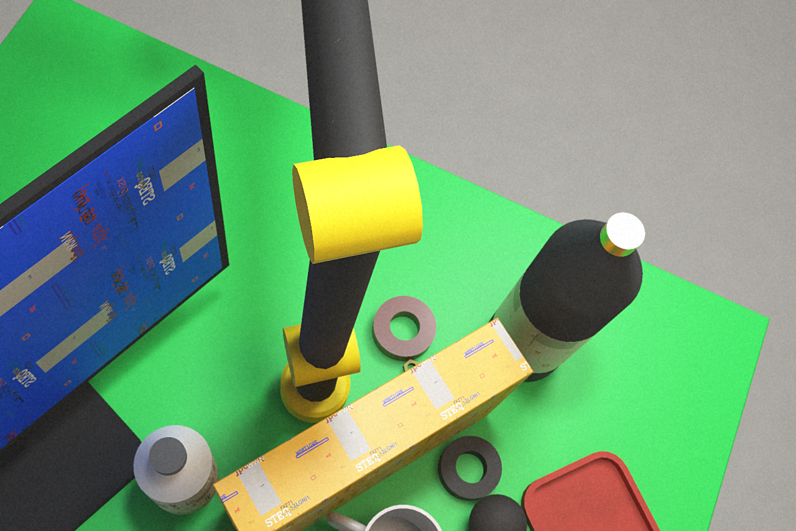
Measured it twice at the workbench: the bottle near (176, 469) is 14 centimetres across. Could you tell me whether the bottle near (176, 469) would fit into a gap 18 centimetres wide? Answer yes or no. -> yes
